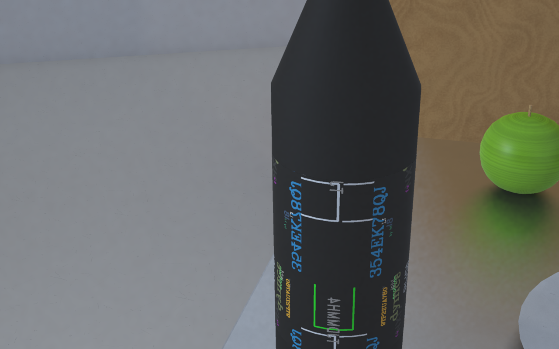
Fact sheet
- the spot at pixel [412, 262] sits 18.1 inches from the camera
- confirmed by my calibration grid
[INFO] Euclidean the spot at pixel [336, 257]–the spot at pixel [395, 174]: 1.7 inches
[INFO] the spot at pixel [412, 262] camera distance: 18.1 inches
